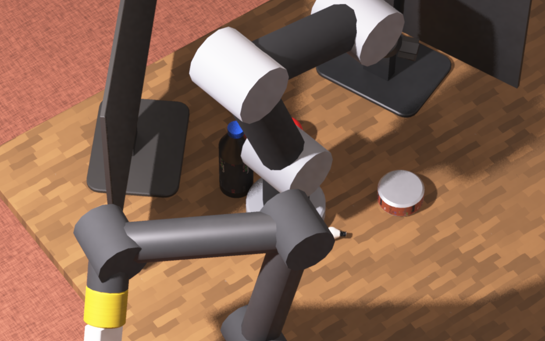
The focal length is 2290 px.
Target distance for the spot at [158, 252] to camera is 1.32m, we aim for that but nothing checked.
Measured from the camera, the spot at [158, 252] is 3.58m away.
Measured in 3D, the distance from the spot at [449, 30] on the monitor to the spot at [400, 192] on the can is 0.31m.
